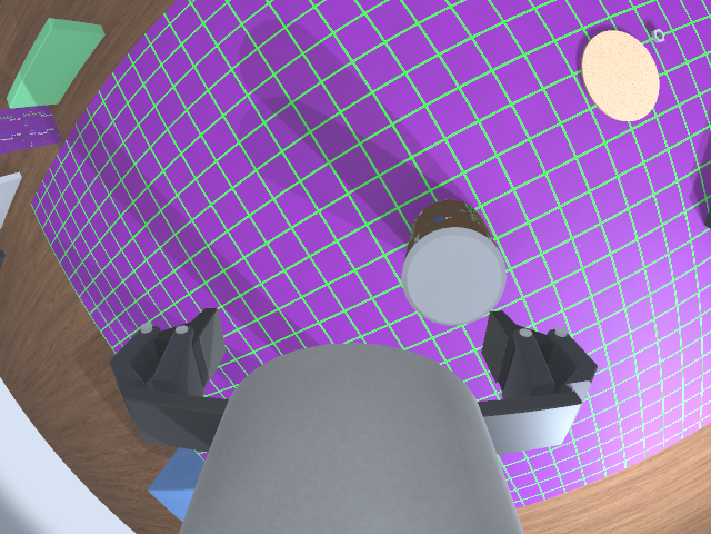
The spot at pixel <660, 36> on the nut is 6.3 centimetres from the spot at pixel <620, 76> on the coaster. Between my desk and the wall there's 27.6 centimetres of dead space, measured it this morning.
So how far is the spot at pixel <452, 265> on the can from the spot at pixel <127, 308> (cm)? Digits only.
39.9
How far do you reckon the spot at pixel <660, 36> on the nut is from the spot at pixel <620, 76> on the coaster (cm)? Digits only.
6.3
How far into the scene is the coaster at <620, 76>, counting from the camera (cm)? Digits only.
20.4
